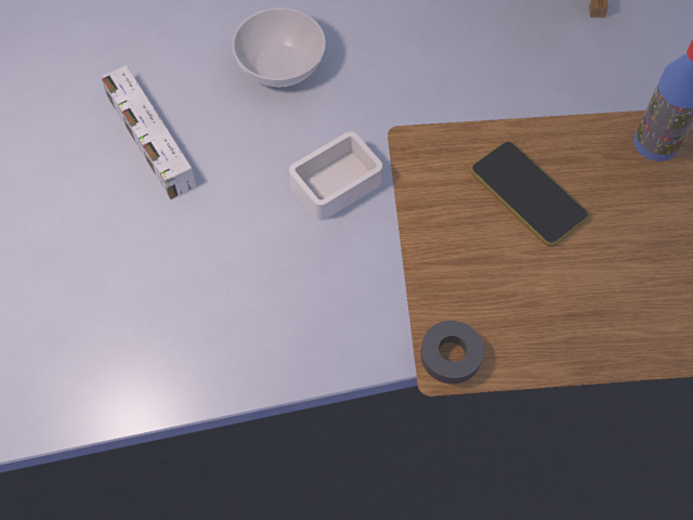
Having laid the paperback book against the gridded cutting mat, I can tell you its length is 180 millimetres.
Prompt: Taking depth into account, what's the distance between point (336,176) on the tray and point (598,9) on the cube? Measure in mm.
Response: approx 448 millimetres

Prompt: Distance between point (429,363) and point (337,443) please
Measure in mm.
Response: Around 997 millimetres, point to point.

